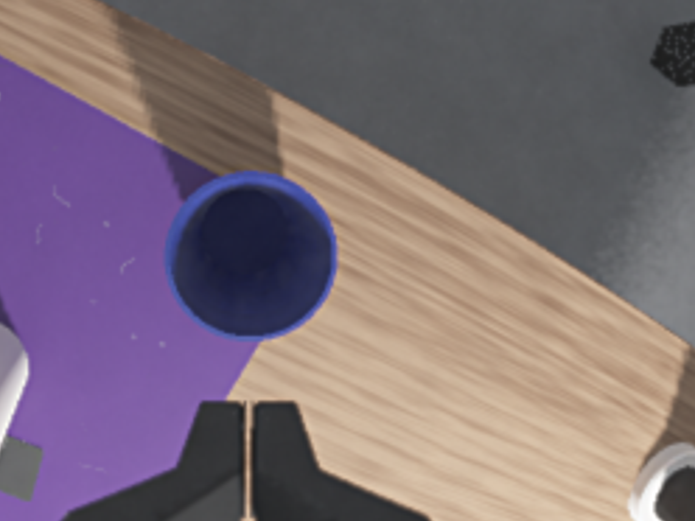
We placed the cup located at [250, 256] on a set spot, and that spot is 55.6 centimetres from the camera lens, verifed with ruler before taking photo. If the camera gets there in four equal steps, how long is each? Going by the figure you gave, it's 13.9 centimetres.
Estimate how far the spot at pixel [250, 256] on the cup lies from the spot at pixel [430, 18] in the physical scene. 140.2 centimetres
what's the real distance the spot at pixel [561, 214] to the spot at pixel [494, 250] 143.7 centimetres
